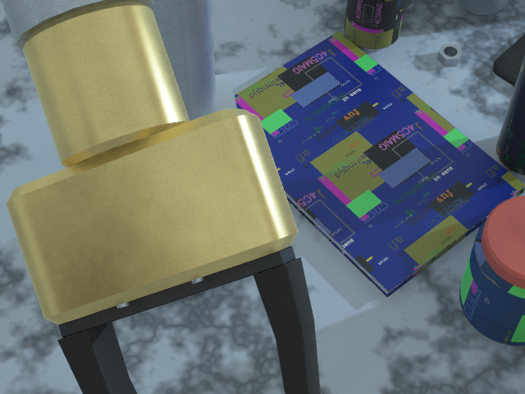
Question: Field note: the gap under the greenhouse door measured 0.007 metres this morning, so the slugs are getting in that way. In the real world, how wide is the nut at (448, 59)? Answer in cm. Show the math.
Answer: Distance from the camera ≈ 91.5 cm
Edges: (438, 55), (461, 55)
Span in the image = 461 - 438 = 23 px
Focal length ≈ 980 px
Real span = distance from the camera * span in the image / focal length = 91.5 * 23 / 980 = 2.1 cm
